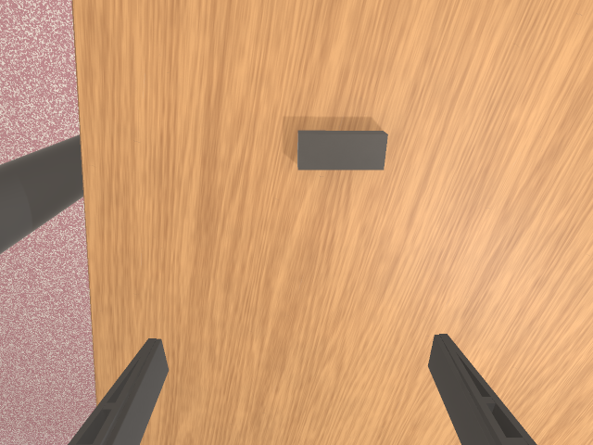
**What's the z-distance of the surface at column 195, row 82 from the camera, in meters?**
0.273 meters

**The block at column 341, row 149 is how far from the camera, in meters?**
0.283 meters

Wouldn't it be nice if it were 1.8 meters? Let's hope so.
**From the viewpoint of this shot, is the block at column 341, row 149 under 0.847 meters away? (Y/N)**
Y

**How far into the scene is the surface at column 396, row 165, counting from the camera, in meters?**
0.306 meters

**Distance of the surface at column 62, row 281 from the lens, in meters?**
1.474 meters

